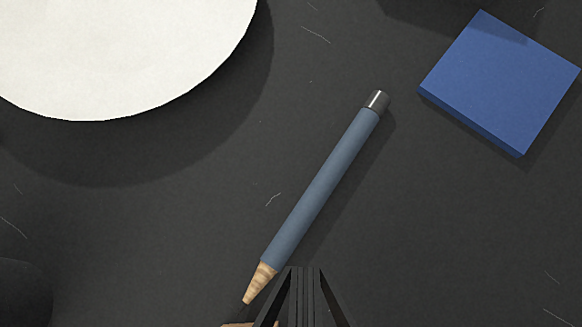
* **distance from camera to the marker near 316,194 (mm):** 189
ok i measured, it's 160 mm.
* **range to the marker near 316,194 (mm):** 160
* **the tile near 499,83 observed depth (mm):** 179
